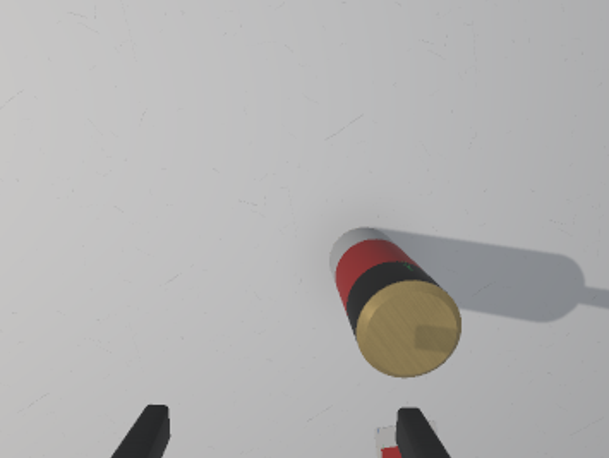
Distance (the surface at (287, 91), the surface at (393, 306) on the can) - 18 centimeters.
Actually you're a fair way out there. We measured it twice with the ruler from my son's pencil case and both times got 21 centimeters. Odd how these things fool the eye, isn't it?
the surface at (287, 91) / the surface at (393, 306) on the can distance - 21 centimeters.
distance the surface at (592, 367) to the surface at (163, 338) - 42.6 centimeters.
